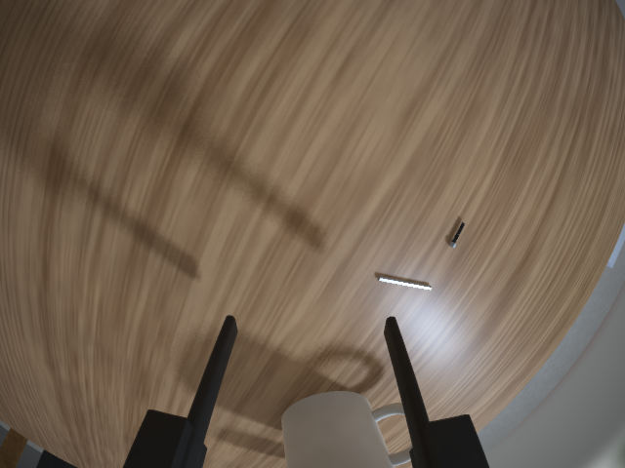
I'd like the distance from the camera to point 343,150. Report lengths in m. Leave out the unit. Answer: 0.129
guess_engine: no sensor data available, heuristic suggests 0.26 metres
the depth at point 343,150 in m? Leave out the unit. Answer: 0.129
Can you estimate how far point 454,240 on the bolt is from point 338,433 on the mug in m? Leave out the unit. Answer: 0.147
